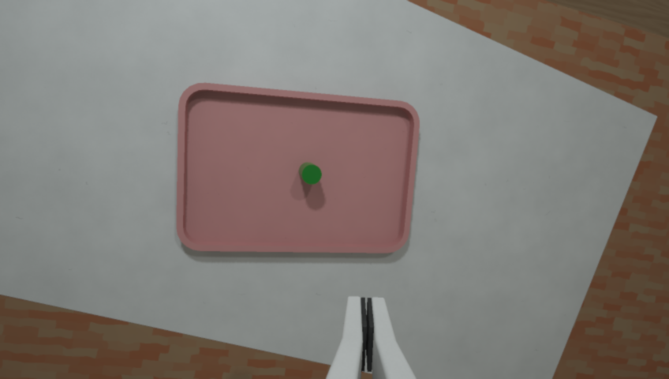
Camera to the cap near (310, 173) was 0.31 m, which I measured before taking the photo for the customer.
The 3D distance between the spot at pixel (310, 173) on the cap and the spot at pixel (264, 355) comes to 0.177 m.
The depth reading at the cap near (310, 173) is 0.31 m.
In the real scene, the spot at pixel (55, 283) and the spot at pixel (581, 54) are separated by 0.509 m, point to point.
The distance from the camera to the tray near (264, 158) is 0.327 m.
